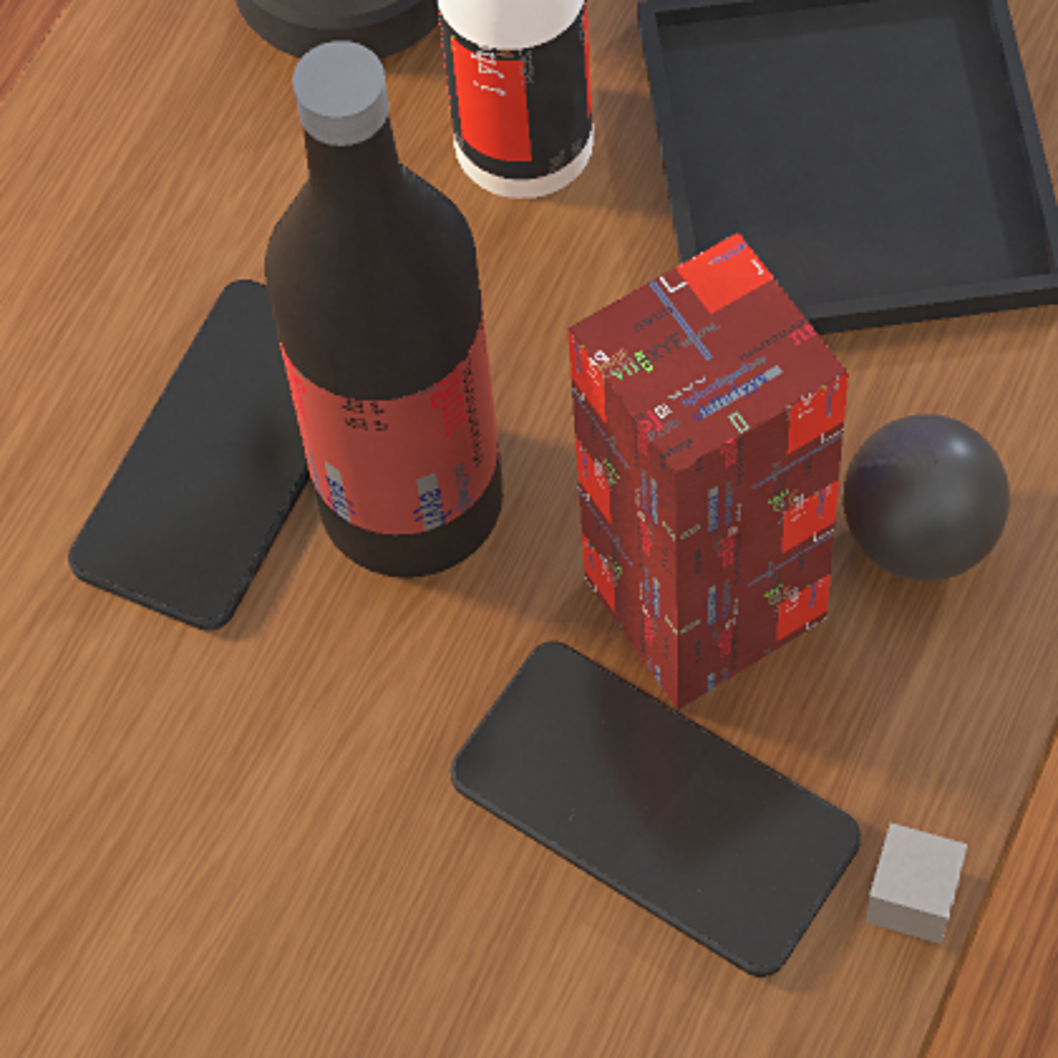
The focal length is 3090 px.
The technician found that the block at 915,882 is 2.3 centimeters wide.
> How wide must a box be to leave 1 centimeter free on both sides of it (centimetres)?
4.3 centimeters
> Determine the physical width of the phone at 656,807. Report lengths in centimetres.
5.7 centimeters
